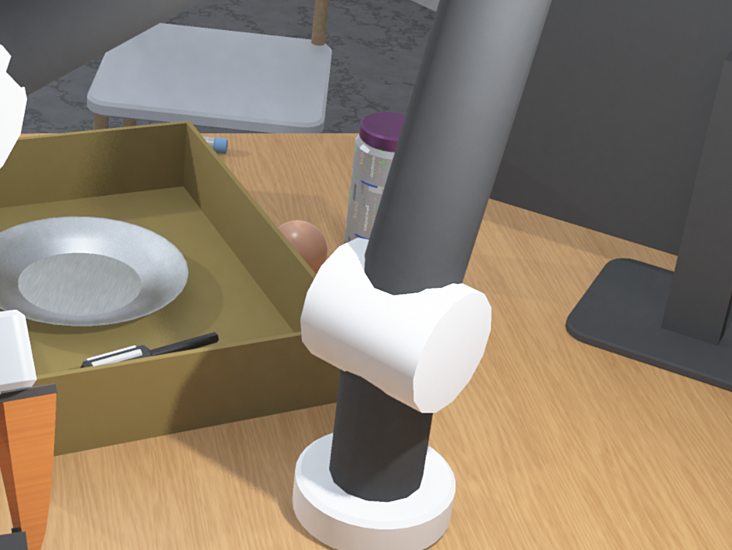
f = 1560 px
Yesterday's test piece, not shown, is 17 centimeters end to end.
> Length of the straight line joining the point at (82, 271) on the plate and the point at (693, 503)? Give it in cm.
approximately 58.9 centimeters
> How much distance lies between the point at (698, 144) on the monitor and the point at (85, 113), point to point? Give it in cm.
approximately 268.9 centimeters
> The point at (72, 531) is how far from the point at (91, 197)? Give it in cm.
approximately 51.2 centimeters
